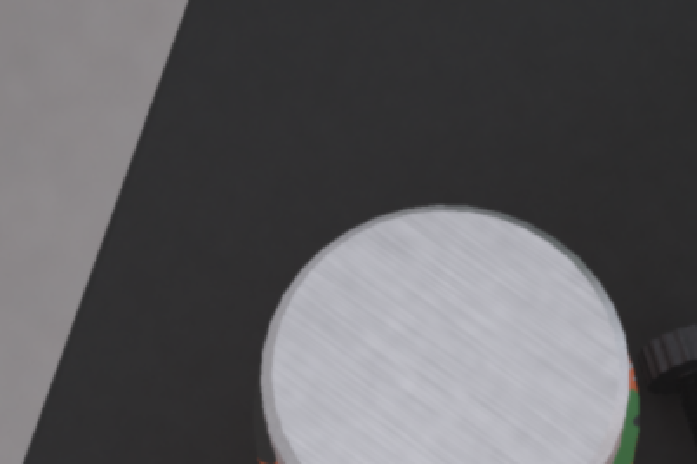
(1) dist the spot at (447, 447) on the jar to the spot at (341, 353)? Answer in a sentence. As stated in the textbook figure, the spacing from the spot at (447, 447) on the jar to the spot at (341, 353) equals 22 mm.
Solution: The spot at (447, 447) on the jar and the spot at (341, 353) are 22 mm apart.
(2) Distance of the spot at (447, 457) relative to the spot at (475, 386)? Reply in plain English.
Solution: Straight-line distance, the spot at (475, 386) to the spot at (447, 457): 12 mm.
